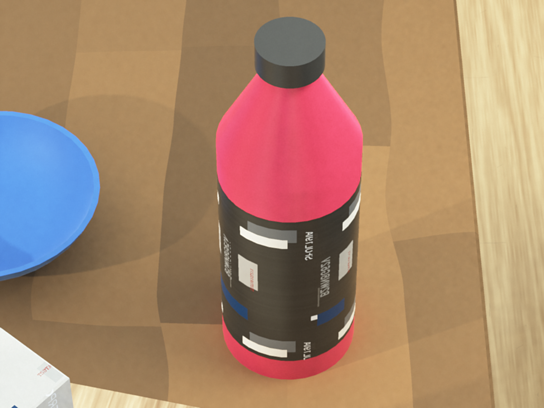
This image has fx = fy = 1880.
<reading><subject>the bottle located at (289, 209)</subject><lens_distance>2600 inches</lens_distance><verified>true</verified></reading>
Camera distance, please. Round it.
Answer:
About 32 inches, going by the photo. Is 2600 inches a typo?
